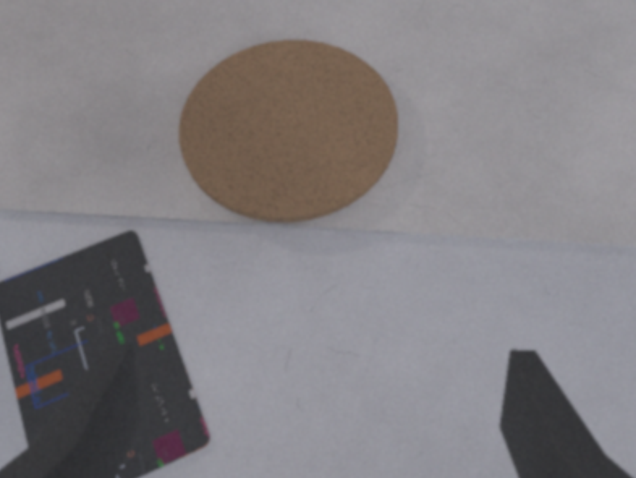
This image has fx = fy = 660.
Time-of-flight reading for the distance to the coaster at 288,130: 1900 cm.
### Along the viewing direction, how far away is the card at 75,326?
about 23.2 cm

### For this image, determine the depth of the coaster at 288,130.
Roughly 26 cm. The 1900 cm figure must have the wrong number or unit.

